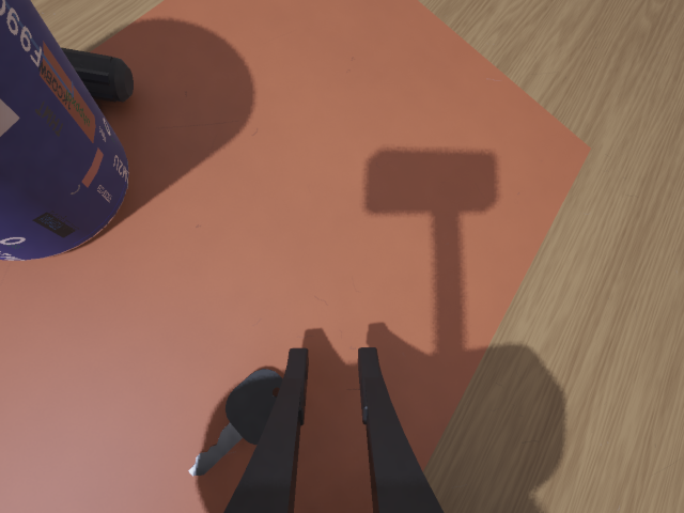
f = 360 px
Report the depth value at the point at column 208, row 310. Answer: around 15.8 cm
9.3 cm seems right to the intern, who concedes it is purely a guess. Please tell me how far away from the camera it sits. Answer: around 15.8 cm
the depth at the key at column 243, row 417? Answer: around 14.9 cm
